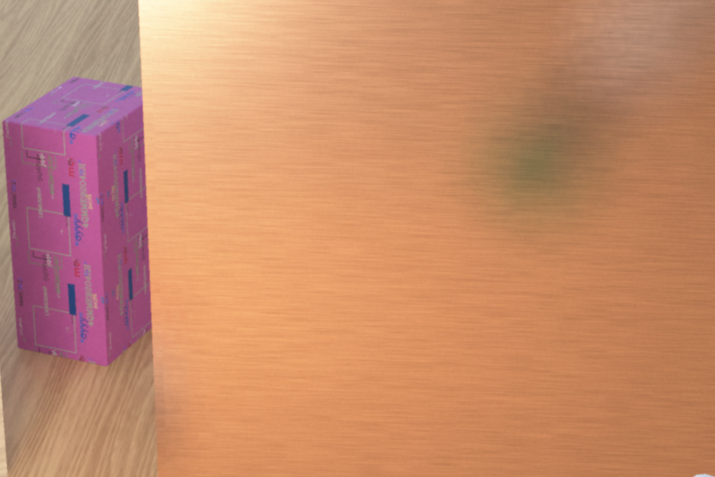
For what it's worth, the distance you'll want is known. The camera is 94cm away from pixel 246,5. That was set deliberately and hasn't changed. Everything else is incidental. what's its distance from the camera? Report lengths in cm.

94 cm

